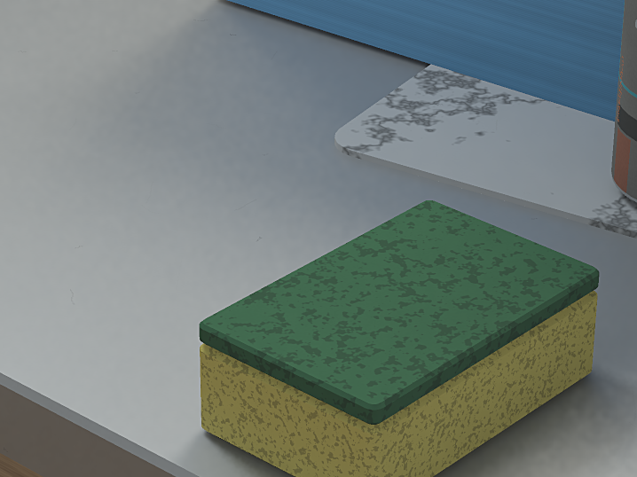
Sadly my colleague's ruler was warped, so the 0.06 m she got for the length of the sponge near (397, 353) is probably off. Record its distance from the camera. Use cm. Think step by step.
Physical size ~ 10.7 cm
Edges: (236, 445), (579, 261)
Size in the image = sqrt((579 - 236)**2 + (445 - 261)**2) = 389 px
Focal length ~ 2380 px
Distance = focal length * physical size / size in the image = 2380 * 10.7 / 389 = 65.5 cm
